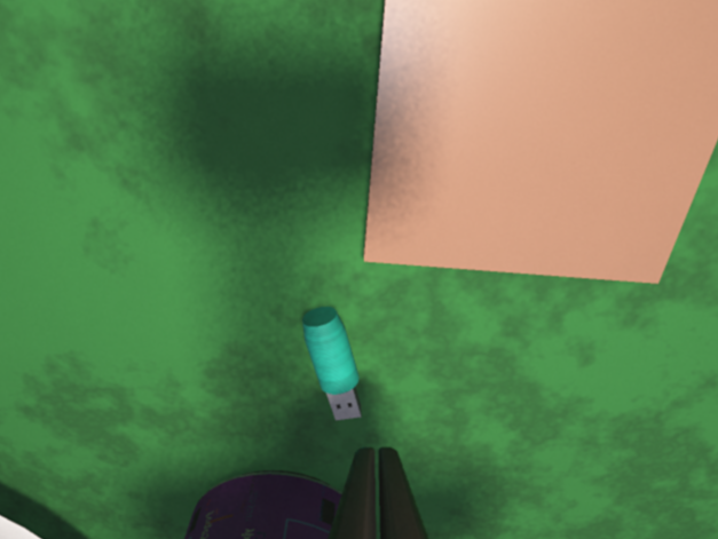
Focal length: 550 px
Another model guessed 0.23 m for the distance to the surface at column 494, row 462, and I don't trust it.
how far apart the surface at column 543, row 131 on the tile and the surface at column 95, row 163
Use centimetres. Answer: 10.9 cm
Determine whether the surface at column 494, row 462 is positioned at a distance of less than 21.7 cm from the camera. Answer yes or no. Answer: Yes
